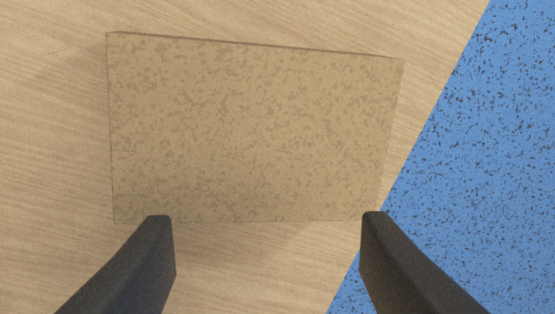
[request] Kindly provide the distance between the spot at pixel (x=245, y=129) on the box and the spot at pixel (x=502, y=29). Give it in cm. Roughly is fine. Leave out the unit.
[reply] 129
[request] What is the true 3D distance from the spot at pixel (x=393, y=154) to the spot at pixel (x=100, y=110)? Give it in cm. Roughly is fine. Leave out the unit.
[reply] 23
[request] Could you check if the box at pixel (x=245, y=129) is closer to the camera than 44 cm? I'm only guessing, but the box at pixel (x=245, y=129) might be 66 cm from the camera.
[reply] yep
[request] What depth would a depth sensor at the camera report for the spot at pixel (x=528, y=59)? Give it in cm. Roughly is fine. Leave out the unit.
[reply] 127
